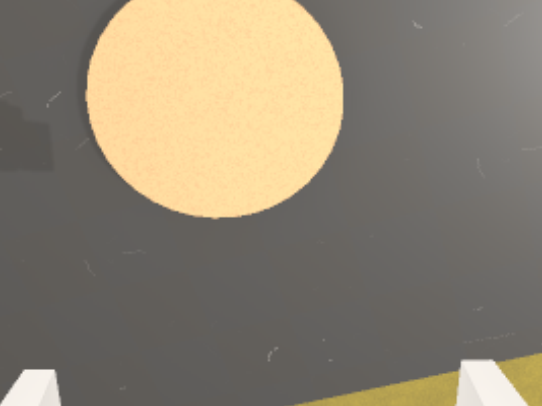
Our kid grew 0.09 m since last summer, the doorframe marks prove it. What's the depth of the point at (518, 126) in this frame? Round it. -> Somewhere near 0.23 m.
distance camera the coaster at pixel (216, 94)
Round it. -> Roughly 0.21 m from the viewpoint.
